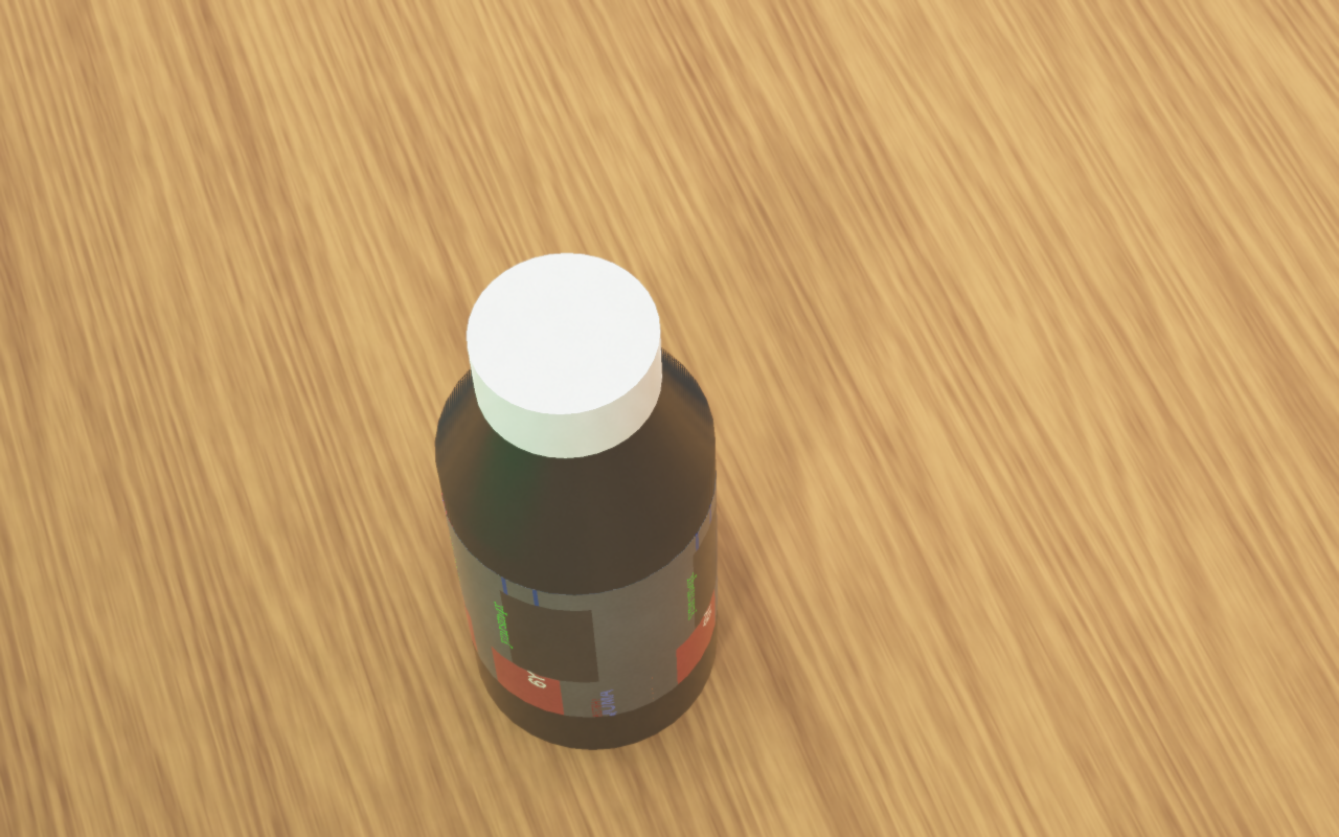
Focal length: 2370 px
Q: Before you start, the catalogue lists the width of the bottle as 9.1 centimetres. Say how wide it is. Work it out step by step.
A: True size ≈ 9.1 cm, as given
So the width is 9.1 cm.
